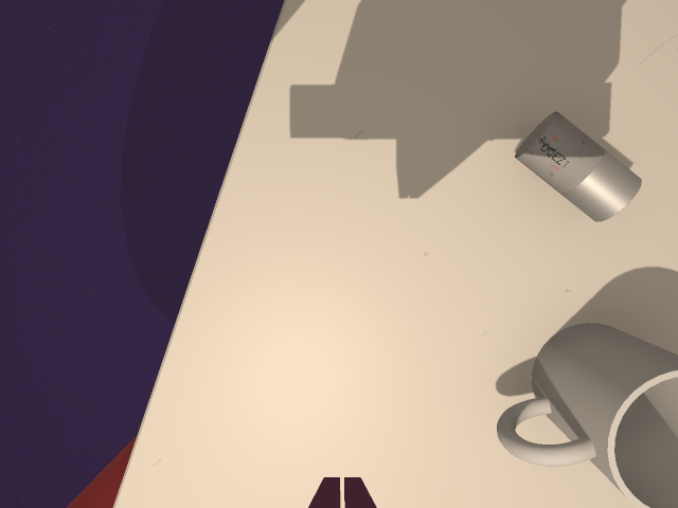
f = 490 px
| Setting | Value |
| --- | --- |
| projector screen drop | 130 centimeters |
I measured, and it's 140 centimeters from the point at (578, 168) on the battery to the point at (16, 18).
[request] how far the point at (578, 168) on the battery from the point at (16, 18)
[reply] 140 centimeters
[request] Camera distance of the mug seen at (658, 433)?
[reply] 28.3 centimeters
